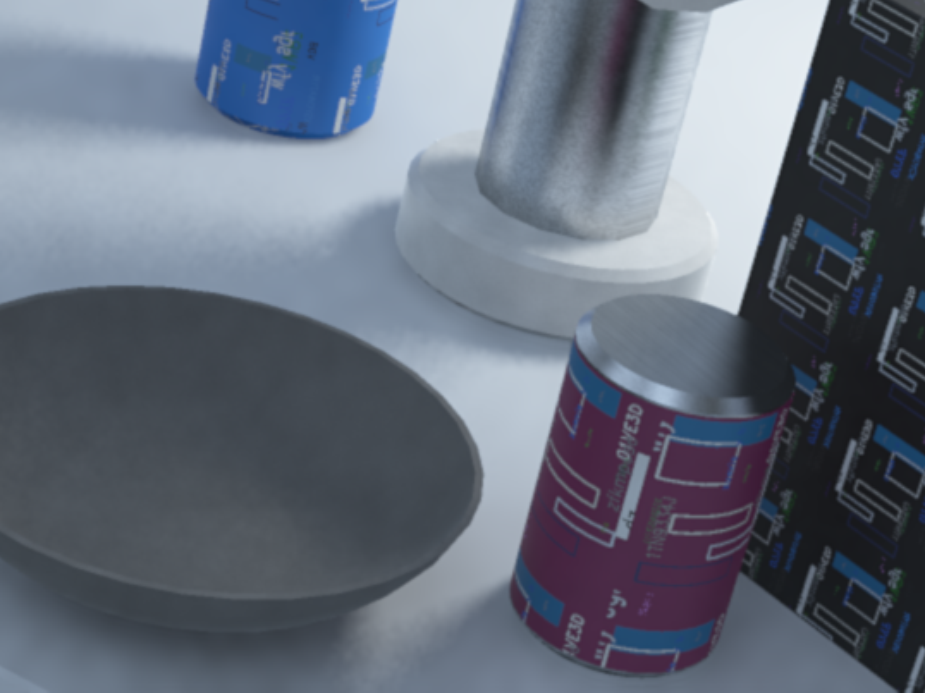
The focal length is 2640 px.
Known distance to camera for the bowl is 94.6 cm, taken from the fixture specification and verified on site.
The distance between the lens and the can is 85.6 cm.
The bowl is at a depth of 94.6 cm.
